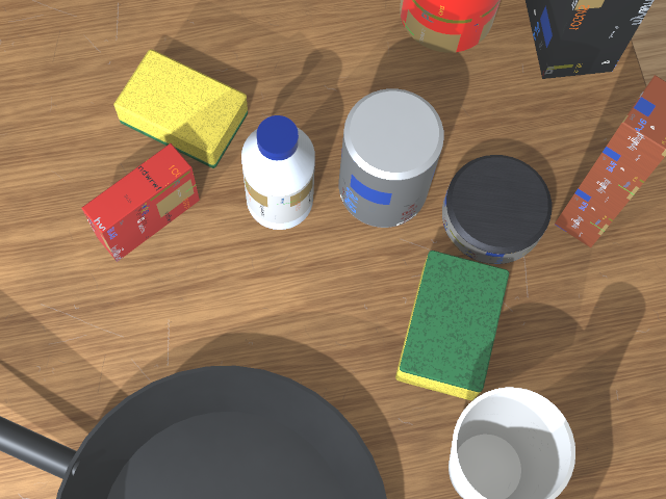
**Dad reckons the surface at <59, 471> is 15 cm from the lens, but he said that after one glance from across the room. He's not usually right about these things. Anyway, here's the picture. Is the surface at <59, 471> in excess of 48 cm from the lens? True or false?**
True

